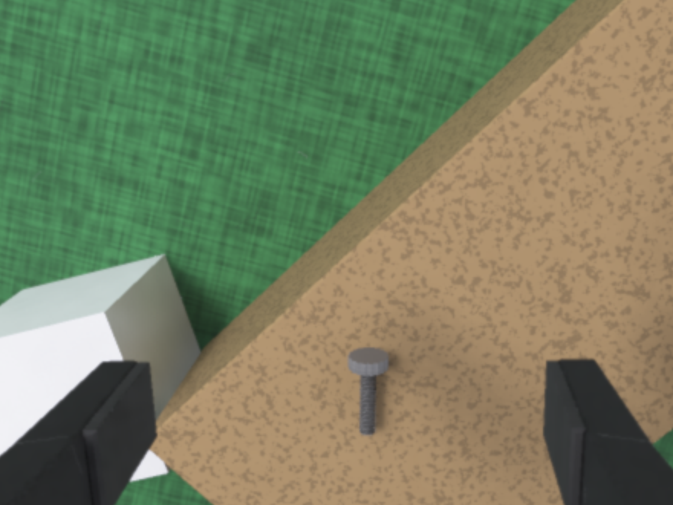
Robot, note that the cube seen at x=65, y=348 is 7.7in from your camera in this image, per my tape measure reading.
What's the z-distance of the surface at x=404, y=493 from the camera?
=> 7.3in.
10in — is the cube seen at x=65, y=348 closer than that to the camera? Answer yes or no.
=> Yes.
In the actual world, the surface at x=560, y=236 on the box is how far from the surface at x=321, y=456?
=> 2.9in.
